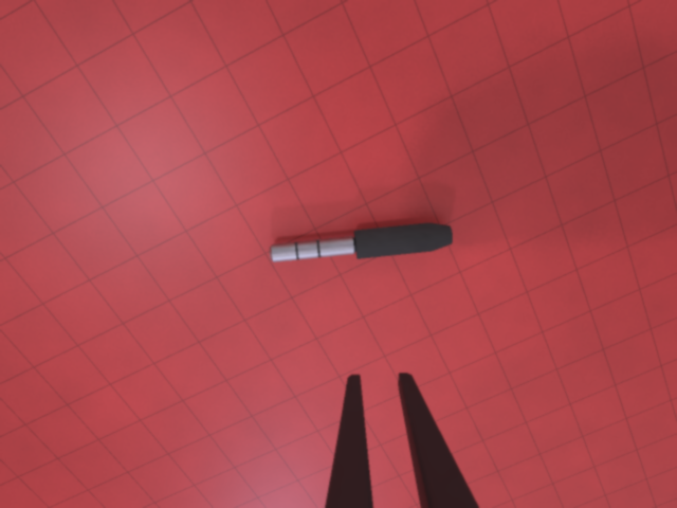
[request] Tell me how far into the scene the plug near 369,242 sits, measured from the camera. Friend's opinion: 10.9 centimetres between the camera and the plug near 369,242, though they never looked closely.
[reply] about 17.1 centimetres
